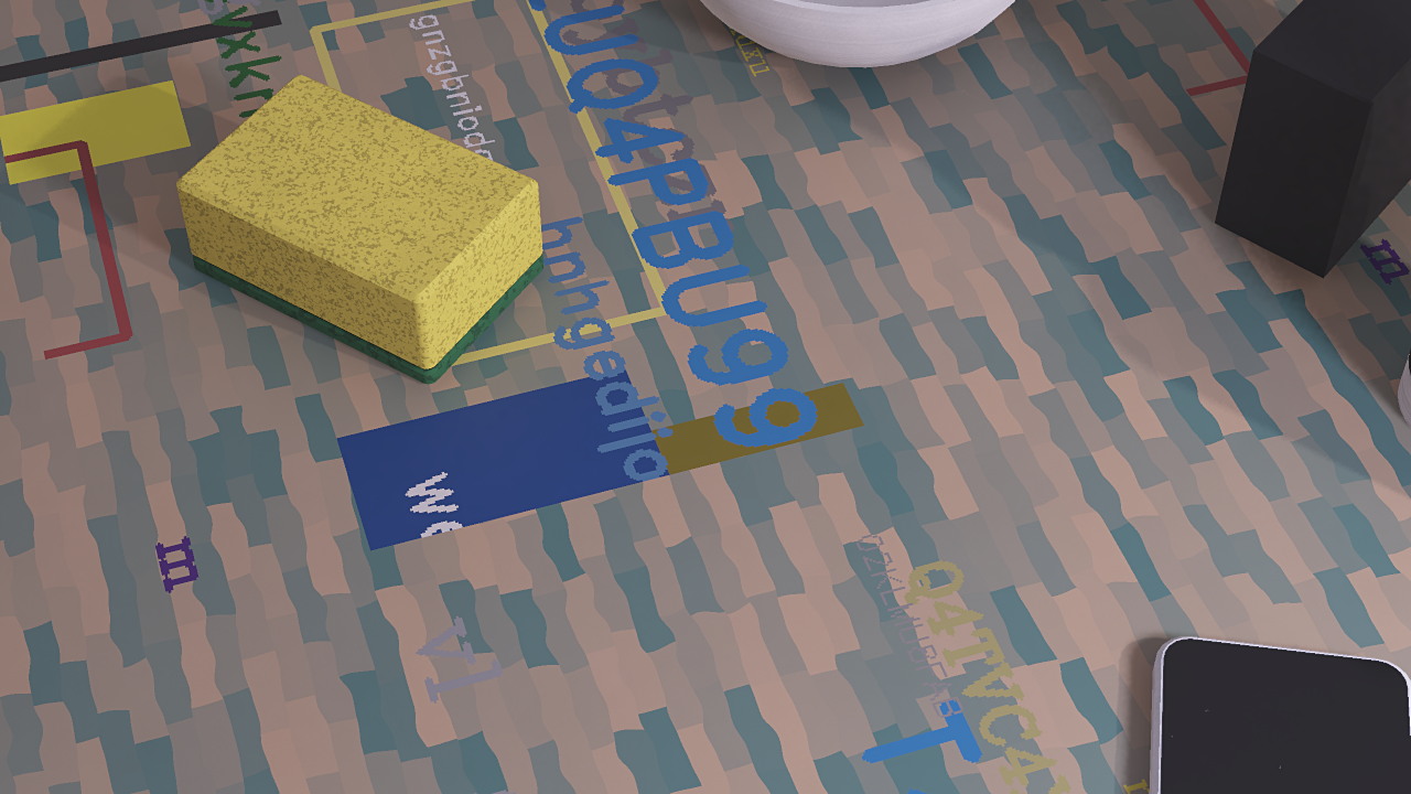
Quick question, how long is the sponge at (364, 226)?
~10.4 centimetres

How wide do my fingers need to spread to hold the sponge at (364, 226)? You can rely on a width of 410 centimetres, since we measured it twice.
It looks closer to 7.1 centimetres, so I'd double-check that 410 centimetres.

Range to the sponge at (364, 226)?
~72.7 centimetres

